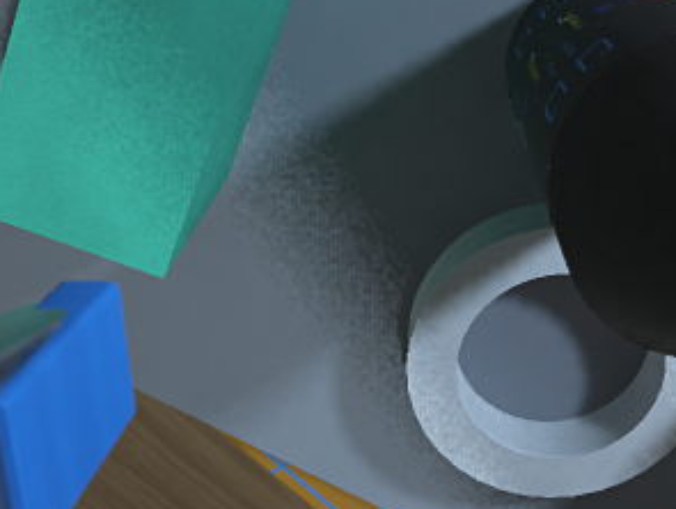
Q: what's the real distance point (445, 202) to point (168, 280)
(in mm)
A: 106 mm.
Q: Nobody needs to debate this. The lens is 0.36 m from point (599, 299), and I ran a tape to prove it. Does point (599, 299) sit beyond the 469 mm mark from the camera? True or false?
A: False.
